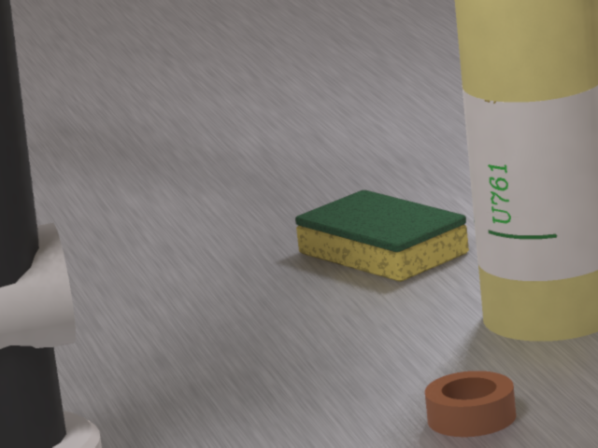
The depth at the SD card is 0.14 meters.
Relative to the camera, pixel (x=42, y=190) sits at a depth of 2.1 meters.
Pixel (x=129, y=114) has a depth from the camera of 2.2 meters.
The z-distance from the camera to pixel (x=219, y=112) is 2.2 meters.
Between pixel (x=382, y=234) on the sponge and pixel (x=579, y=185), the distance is 0.2 meters.
